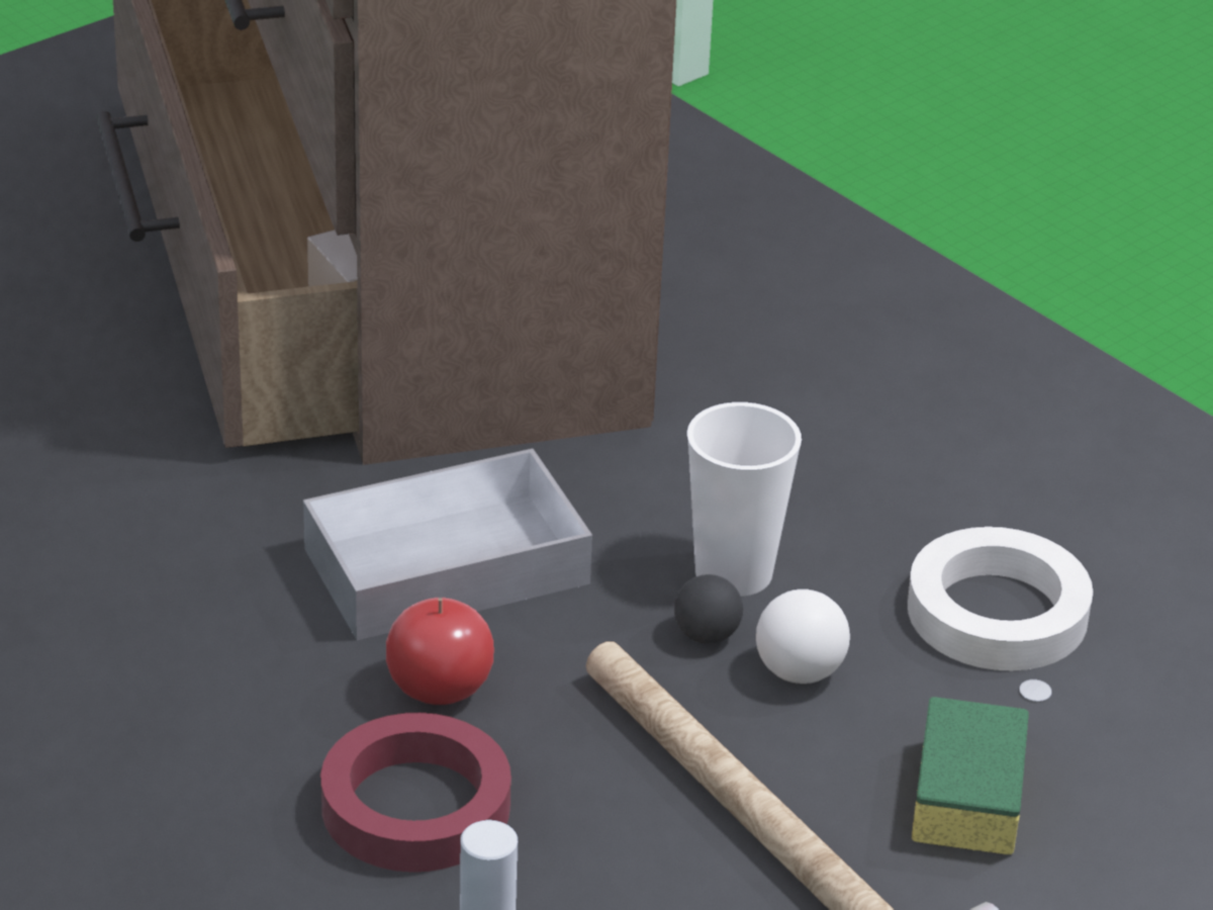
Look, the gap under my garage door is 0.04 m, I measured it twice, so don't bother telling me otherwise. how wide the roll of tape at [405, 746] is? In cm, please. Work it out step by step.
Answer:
Depth ≈ 180.6 cm
Edge pixels: (321, 792), (509, 792)
Size in pixels = 509 - 321 = 188 px
Focal length ≈ 3160 px
True size = depth * size in pixels / focal length = 180.6 * 188 / 3160 = 10.7 cm
